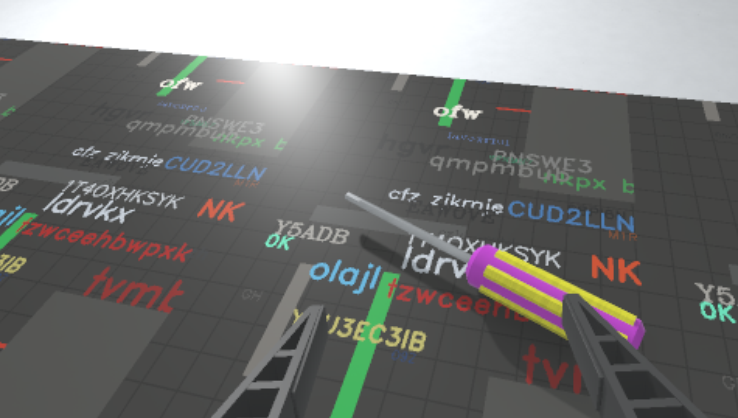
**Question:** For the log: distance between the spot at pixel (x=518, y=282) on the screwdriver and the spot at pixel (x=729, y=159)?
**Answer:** ~17 cm

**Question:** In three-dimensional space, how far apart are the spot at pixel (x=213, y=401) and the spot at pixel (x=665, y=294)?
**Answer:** ~20.4 cm

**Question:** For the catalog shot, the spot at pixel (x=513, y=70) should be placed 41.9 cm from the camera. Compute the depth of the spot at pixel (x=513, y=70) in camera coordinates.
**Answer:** ~167.4 cm

